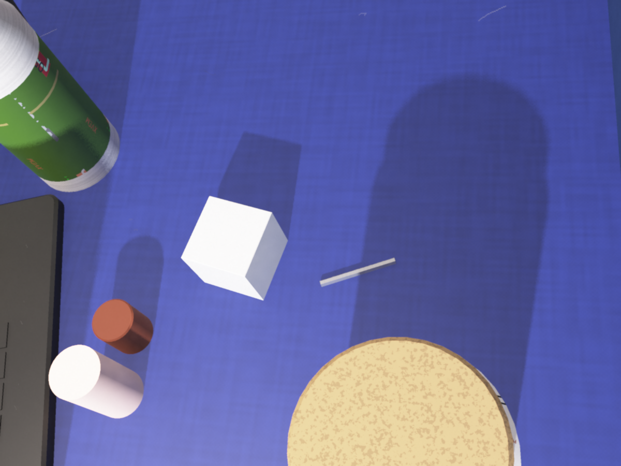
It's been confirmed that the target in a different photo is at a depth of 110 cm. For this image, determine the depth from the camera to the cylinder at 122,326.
About 39.2 cm.

